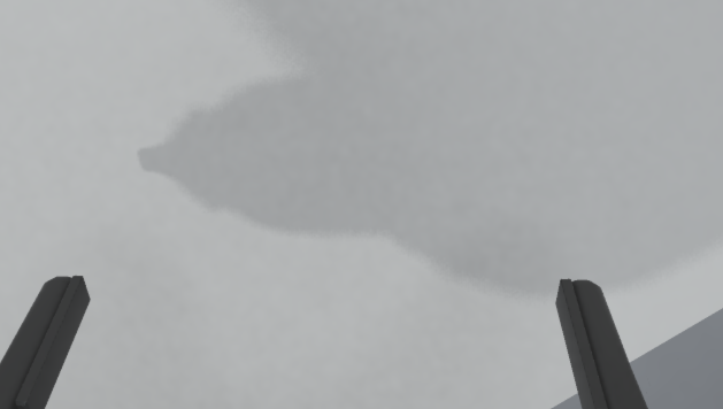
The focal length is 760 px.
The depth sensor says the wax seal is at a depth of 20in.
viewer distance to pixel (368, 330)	7.4in.
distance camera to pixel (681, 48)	5.5in.
